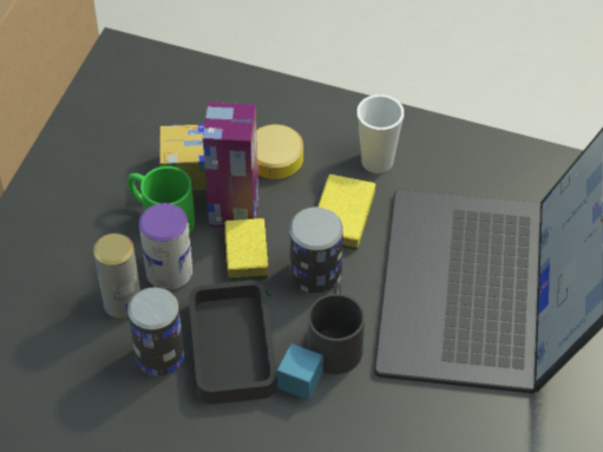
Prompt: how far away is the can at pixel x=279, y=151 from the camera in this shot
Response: 2.2 m.

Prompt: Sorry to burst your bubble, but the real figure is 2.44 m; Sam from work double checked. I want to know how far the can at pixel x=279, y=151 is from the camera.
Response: No need to estimate: it's 2.44 m.

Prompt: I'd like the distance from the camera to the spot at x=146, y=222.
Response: That's 2.23 m.

